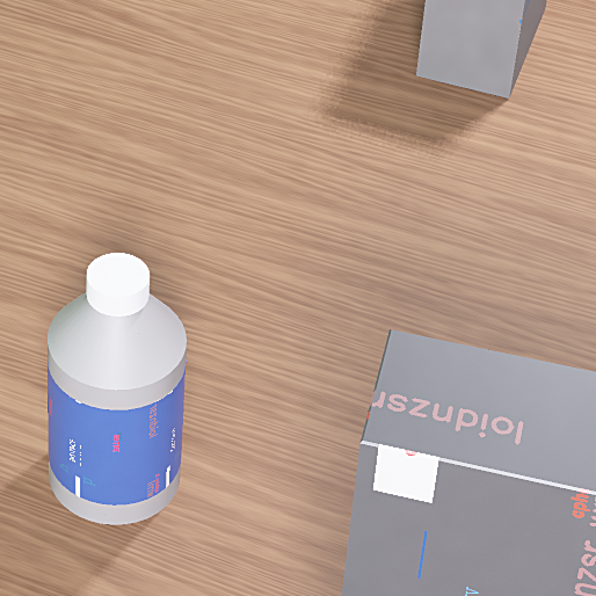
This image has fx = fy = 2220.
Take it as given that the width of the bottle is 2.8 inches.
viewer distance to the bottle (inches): 45
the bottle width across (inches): 2.8
